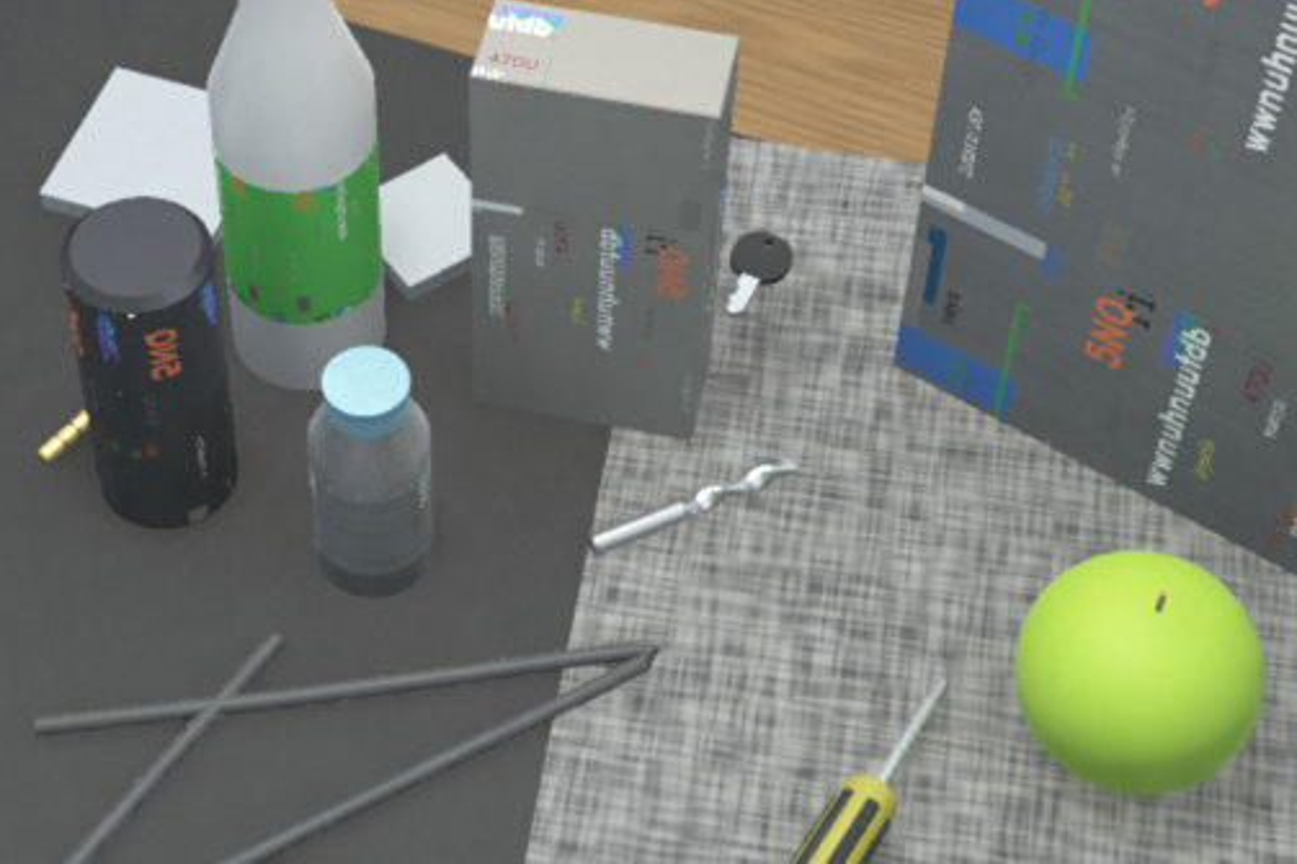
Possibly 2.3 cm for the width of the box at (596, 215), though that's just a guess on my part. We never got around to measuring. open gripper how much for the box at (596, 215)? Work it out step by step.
Distance ≈ 100.2 cm
Opposite edges: (473, 208), (720, 231)
Size in pixels = √((720 − 473)² + (231 − 208)²) = 248 px
Focal length ≈ 2850 px
Physical size = distance × size in pixels ÷ focal length = 100.2 × 248 ÷ 2850 = 8.7 cm
